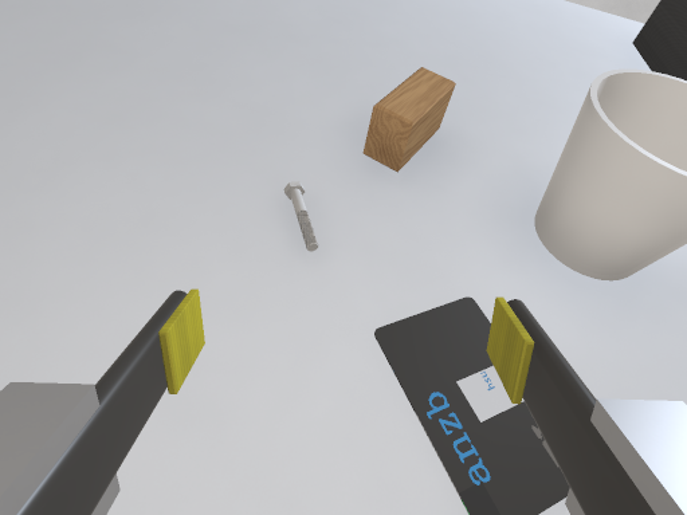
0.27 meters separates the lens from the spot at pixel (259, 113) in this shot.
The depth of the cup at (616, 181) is 0.18 meters.
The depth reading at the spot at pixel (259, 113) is 0.27 meters.
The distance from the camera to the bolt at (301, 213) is 0.21 meters.
